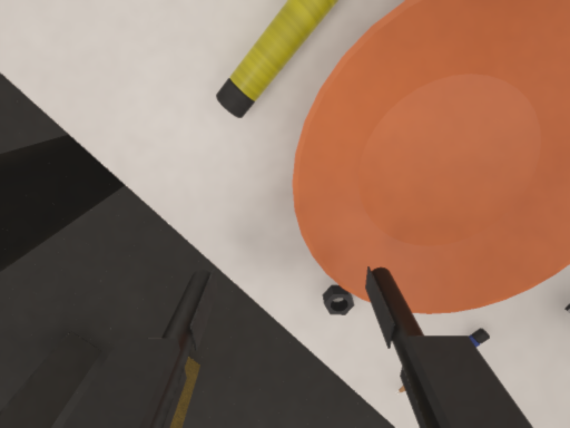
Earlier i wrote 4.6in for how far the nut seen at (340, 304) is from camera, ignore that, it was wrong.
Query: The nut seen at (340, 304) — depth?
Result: About 8.5in.
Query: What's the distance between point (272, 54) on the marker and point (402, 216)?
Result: About 4.7in.
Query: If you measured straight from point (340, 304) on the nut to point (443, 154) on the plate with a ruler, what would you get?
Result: About 4.9in.
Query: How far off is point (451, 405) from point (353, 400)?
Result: About 73.8in.
